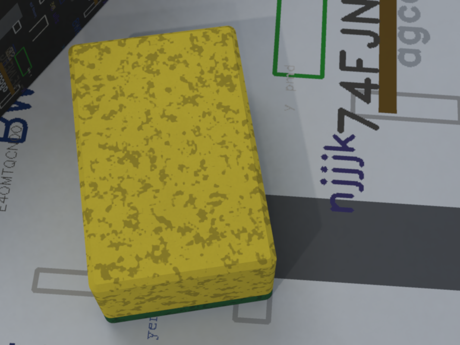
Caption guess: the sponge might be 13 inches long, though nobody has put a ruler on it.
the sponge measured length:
3.9 inches
